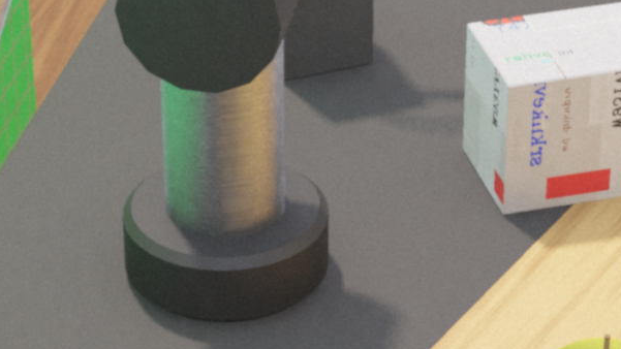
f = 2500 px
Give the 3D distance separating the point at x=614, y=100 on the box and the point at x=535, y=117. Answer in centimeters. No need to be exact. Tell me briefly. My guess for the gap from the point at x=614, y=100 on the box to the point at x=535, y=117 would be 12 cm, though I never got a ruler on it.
I get 4 cm.
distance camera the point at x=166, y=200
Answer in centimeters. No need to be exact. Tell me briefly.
Roughly 112 cm from the viewpoint.
